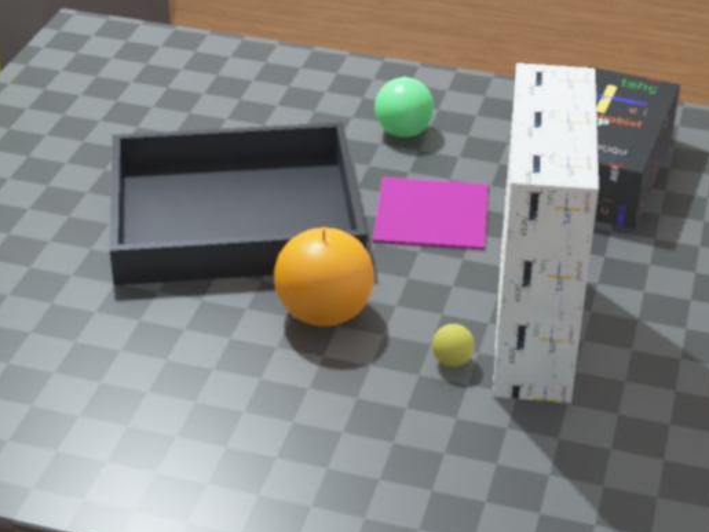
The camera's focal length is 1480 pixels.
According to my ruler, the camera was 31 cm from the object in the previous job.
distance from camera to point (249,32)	332 cm.
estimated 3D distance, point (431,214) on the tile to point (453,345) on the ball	21 cm.
